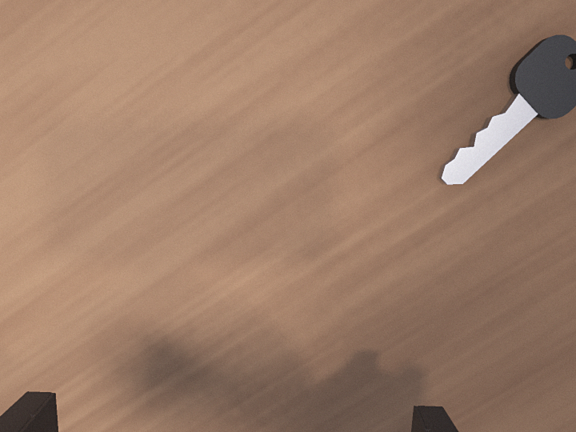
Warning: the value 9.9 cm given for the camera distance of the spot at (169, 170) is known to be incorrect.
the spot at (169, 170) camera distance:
13.6 cm.
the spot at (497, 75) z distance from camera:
13 cm.
